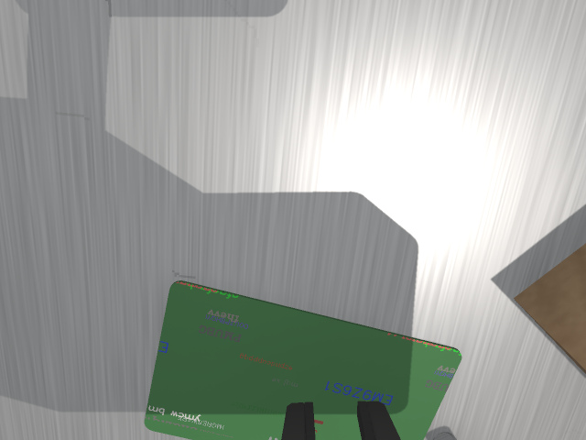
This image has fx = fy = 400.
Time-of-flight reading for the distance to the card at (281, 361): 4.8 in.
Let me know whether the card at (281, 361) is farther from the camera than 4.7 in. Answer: yep
